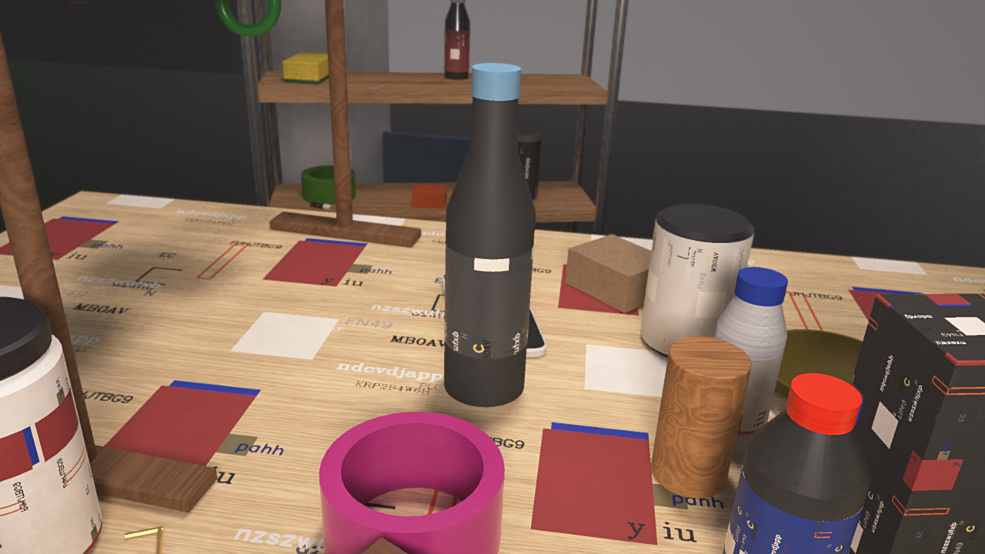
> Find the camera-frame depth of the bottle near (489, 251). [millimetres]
Looks like 492 mm.
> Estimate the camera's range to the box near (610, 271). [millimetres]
680 mm from the camera.
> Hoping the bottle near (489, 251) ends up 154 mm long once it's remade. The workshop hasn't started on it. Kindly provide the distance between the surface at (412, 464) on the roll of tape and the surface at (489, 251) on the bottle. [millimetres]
Straight line: 140 mm.
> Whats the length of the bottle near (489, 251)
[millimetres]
It measures roughly 234 mm.
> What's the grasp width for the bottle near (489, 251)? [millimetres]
Roughly 58 mm.
